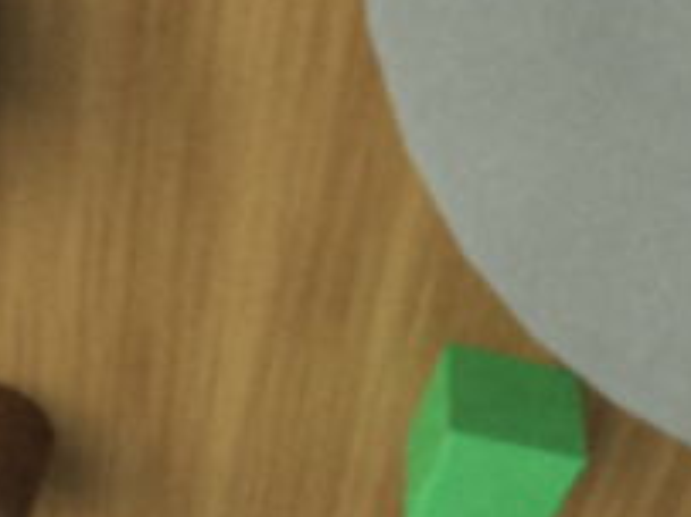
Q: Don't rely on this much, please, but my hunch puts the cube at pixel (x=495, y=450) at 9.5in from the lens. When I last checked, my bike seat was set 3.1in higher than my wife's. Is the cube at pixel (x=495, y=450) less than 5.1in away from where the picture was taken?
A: No
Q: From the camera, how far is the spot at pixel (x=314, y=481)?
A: The camera is 9.7in from the spot at pixel (x=314, y=481).
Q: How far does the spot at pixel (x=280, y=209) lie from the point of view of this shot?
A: Roughly 8.2in from the viewpoint.
